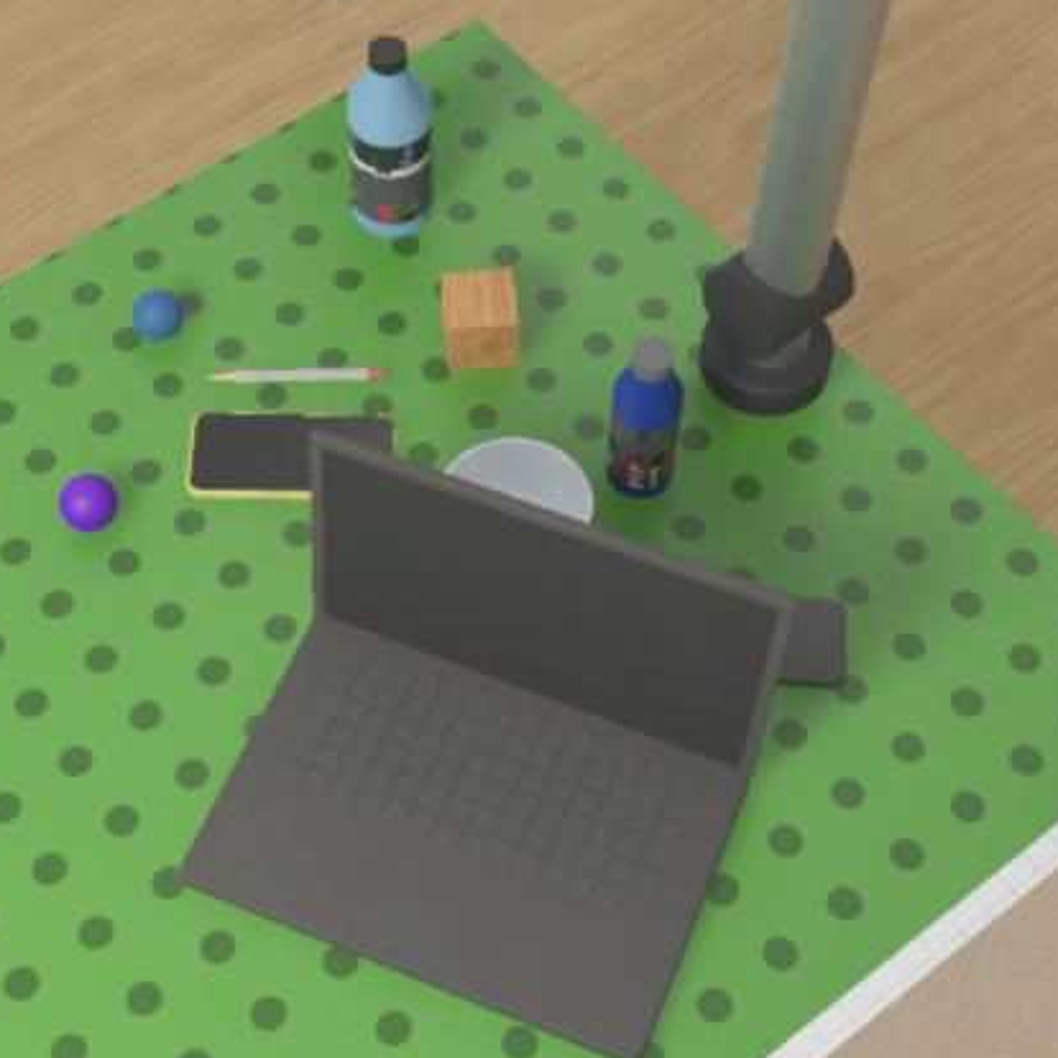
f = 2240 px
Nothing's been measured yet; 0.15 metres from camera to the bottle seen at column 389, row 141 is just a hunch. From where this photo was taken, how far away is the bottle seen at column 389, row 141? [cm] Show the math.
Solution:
Real span ≈ 6.2 cm
Edges: (348, 137), (430, 135)
Apparent span = √((430 − 348)² + (137 − 135)²) = 82 px
Distance = focal length × real span / apparent span = 2240 × 6.2 / 82 = 169.4 cm
